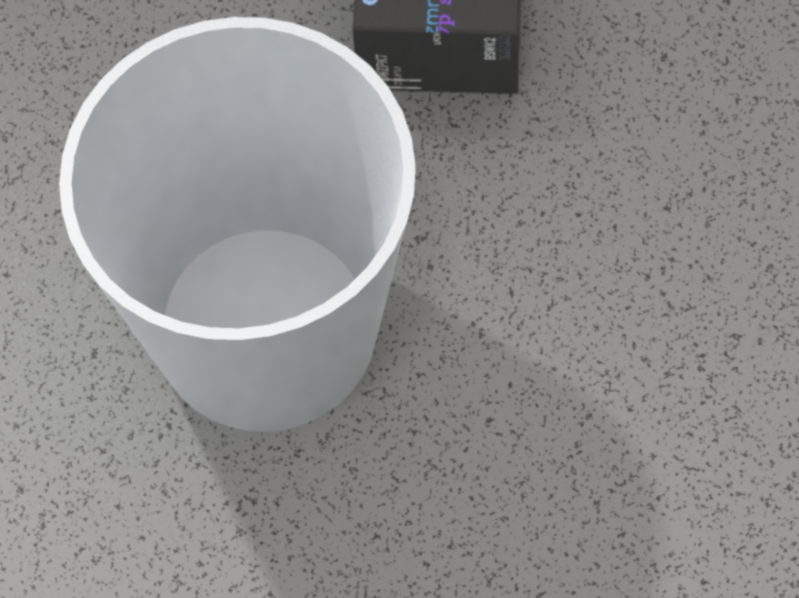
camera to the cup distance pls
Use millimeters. 852 millimetres
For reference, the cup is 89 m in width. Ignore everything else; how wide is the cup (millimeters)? Roughly 89 millimetres. The 89 m figure must have the wrong number or unit.
